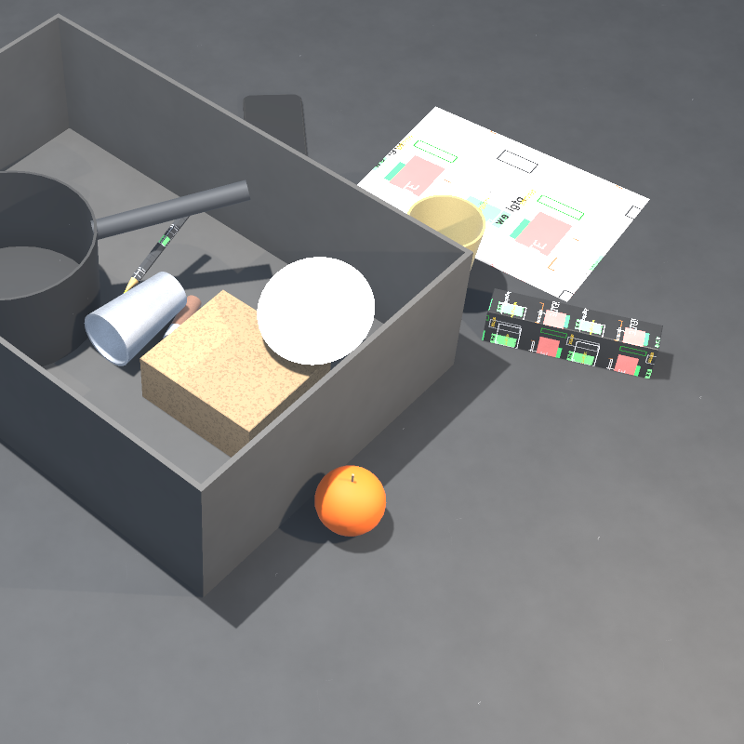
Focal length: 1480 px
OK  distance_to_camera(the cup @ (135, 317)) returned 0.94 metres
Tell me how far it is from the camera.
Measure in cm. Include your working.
Depth ≈ 94.0 cm (from the question)
There's nothing to calculate: the depth is 94.0 cm.
